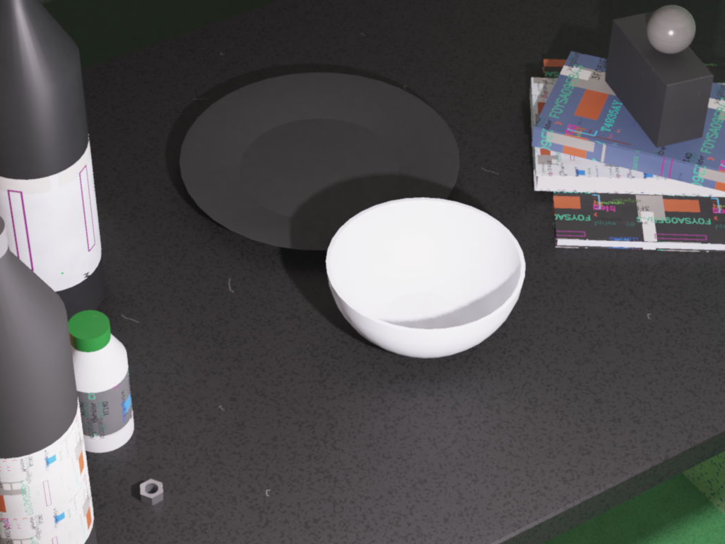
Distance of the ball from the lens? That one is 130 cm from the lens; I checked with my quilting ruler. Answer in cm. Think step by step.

Distance from the camera: about 130.0 cm, as given
Answer: 130.0 cm
